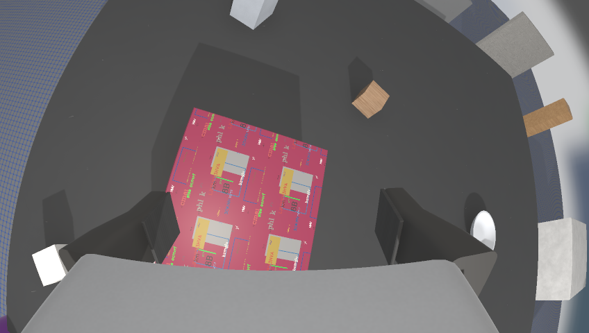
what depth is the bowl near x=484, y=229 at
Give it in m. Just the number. 0.41
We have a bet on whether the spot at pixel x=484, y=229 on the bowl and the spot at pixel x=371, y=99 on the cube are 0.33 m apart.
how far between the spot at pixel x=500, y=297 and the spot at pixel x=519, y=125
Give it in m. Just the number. 0.51
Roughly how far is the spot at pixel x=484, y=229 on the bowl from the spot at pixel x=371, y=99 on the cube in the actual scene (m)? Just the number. 0.34
